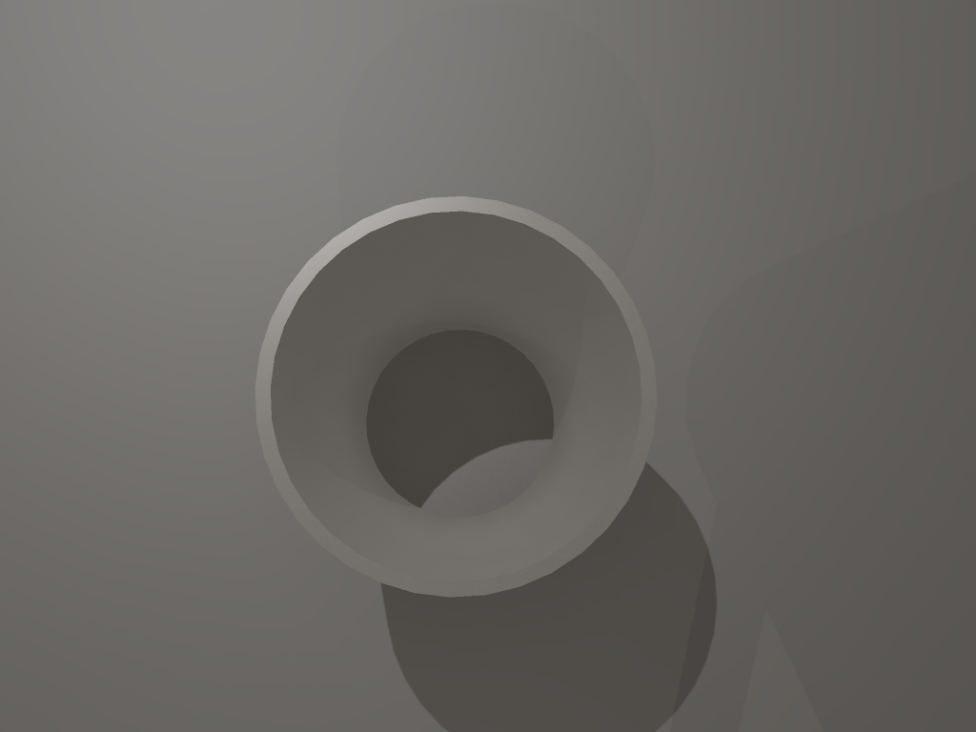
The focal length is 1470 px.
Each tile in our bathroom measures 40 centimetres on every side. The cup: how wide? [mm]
Close to 78 mm.
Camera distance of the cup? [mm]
Maybe 385 mm.
